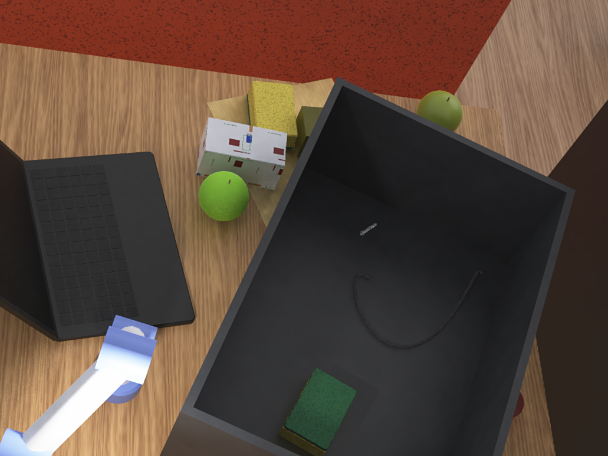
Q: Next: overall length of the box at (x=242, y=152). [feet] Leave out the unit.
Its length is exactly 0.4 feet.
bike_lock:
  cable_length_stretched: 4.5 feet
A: 0.4
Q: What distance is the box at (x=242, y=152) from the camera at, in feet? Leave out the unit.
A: 5.5
